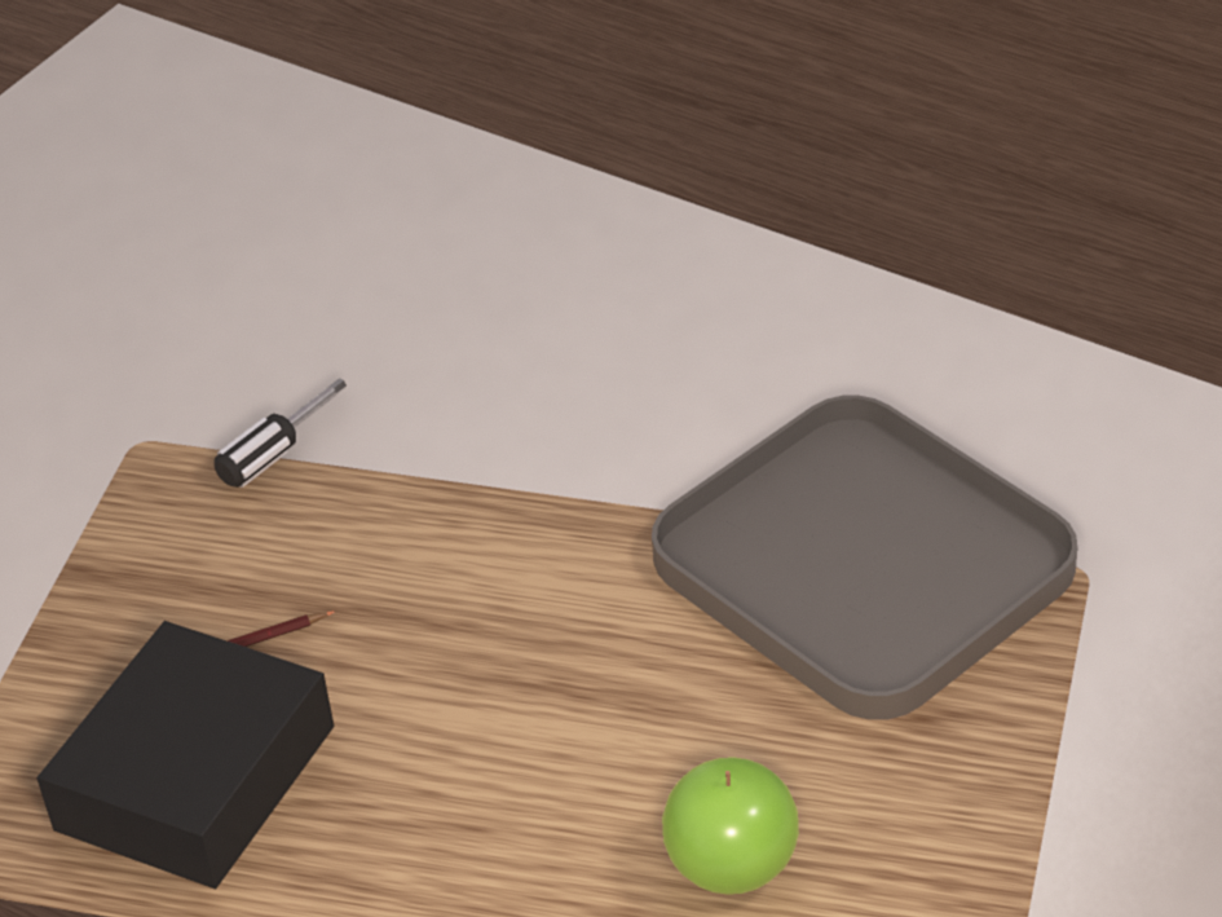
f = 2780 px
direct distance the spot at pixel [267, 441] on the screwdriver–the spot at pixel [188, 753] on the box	0.28 m.
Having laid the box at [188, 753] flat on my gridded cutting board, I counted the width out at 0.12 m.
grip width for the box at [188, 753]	0.12 m.
